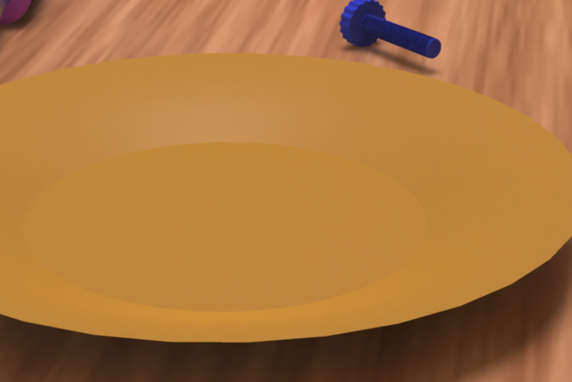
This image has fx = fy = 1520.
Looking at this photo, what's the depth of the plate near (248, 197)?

46 centimeters, roughly.

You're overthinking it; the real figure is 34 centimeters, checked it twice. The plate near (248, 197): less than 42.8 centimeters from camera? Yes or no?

Yes.

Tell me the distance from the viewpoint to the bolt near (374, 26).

That's 43.9 centimeters.

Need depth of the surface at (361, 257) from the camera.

31.2 centimeters from the camera.

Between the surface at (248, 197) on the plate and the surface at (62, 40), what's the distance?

I get 13.3 centimeters.

